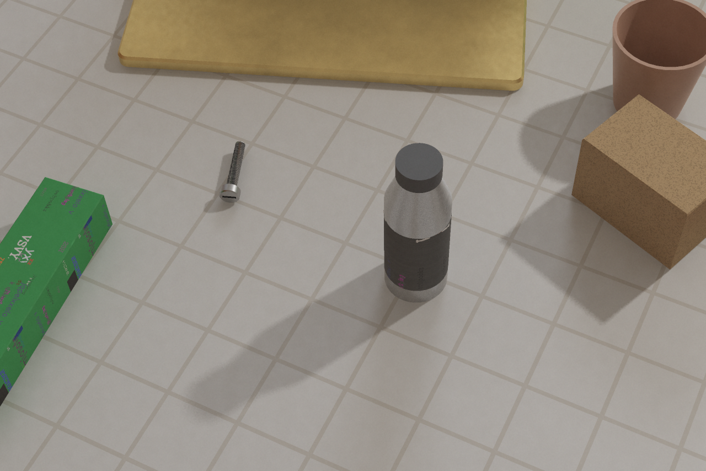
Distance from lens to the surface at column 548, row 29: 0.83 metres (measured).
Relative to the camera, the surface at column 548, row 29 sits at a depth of 0.83 metres.
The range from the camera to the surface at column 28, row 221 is 0.71 metres.
